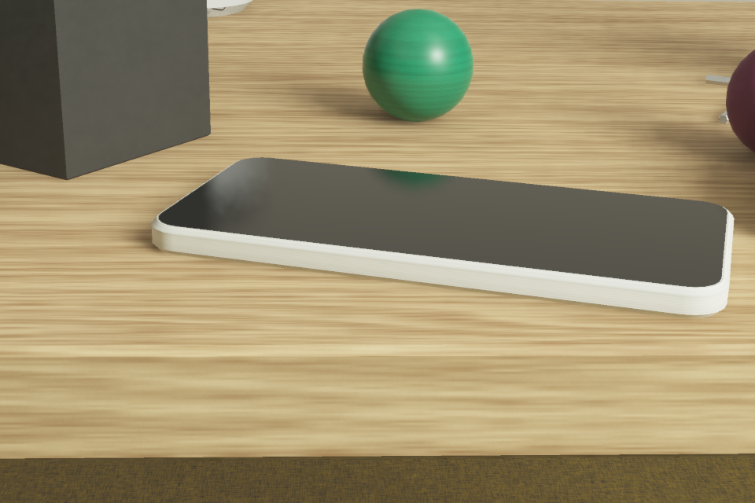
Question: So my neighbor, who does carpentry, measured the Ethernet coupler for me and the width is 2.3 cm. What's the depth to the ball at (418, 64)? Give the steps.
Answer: Real span ≈ 4.1 cm
Edges: (362, 65), (473, 65)
Apparent span = 473 - 362 = 111 px
Focal length ≈ 1230 px
Distance from the camera = focal length * real span / apparent span = 1230 * 4.1 / 111 = 45.4 cm
